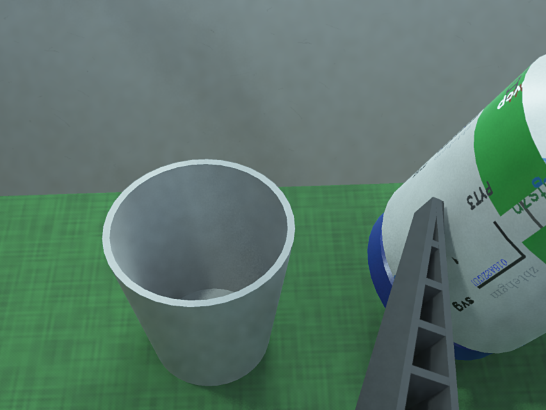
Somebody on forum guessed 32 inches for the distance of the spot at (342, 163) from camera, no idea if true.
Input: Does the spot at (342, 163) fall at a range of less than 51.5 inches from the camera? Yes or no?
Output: Yes
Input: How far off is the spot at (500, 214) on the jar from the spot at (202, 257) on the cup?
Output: 6.3 inches
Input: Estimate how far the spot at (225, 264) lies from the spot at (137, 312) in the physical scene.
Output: 2.8 inches
